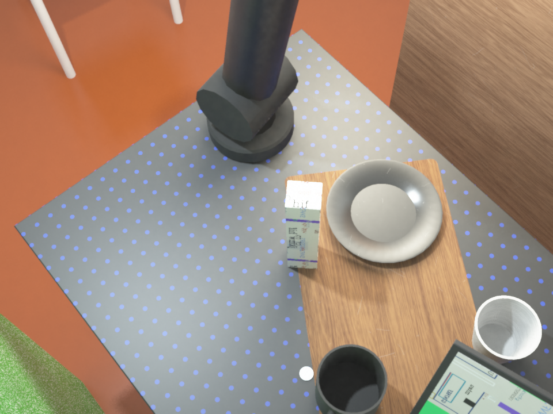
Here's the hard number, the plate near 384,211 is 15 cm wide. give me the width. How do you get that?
Physical size ~ 15.0 cm (given)
No estimate is needed, so the answer is 15.0 cm.
